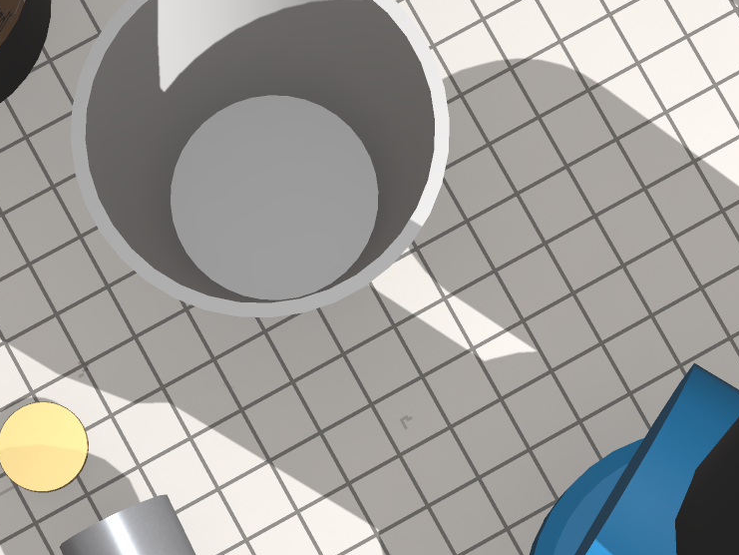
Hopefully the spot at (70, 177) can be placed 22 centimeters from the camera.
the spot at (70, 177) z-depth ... 68 centimeters
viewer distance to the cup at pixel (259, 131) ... 67 centimeters
